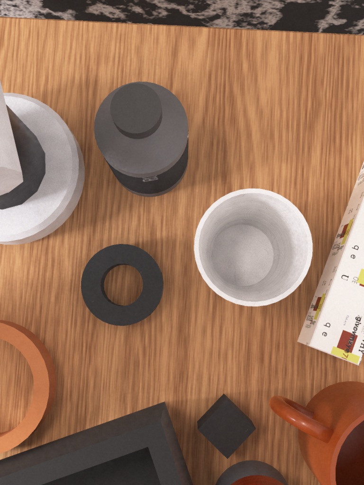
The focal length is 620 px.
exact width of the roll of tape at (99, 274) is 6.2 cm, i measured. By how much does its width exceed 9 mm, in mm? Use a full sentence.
Going by the figure you gave, it's 53 mm.

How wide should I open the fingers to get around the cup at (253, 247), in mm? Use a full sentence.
Edge to edge, the cup at (253, 247) spans 77 mm.

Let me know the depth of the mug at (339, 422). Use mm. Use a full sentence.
The depth of the mug at (339, 422) is 388 mm.

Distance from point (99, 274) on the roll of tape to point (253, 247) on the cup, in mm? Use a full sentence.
Taking depth into account, point (253, 247) on the cup and point (99, 274) on the roll of tape are 121 mm apart.

